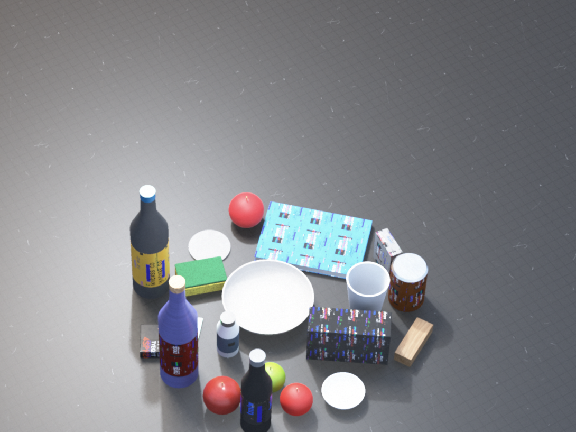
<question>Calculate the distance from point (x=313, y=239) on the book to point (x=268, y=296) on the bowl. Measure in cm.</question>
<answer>17</answer>
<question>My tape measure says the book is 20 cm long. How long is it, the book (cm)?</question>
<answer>20</answer>
